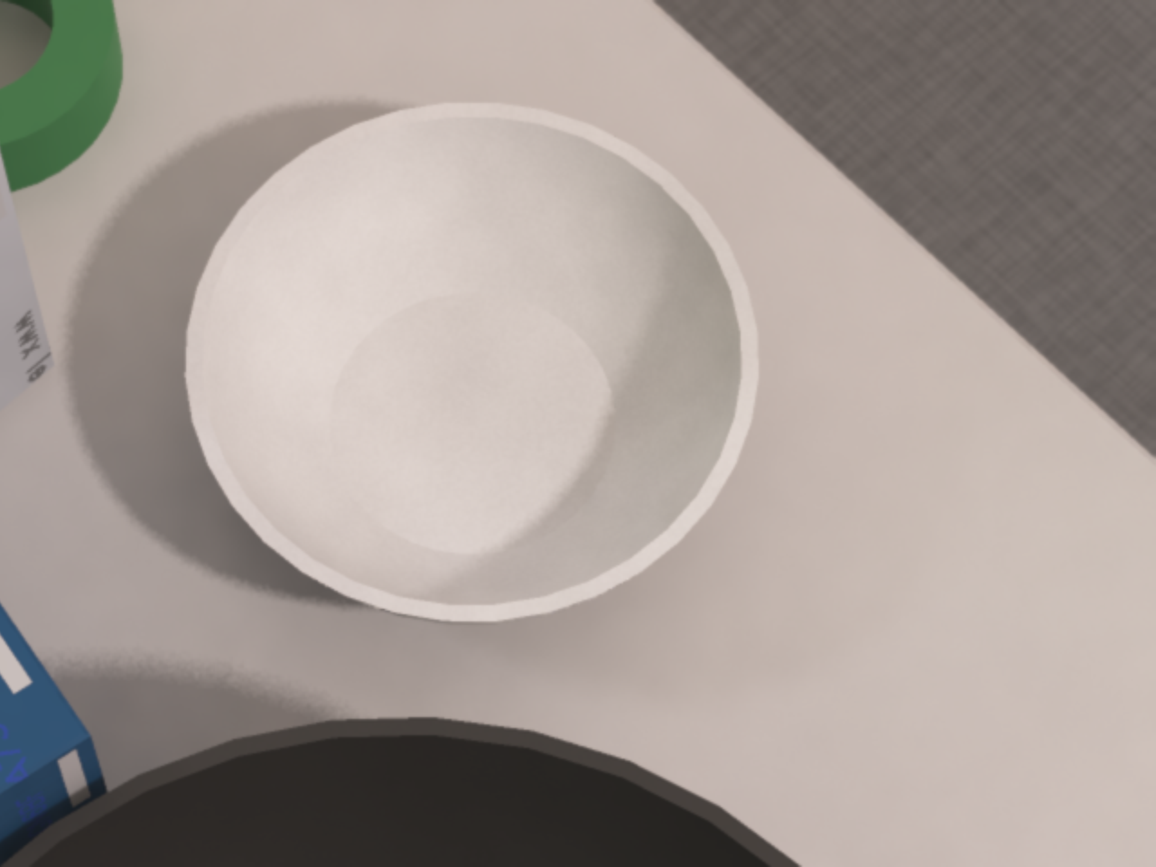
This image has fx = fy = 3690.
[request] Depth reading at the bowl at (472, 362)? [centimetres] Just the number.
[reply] 68.6
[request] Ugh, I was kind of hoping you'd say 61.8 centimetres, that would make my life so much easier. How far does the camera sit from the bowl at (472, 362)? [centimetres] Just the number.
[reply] 68.6
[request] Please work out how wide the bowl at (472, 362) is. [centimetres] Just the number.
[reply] 10.1
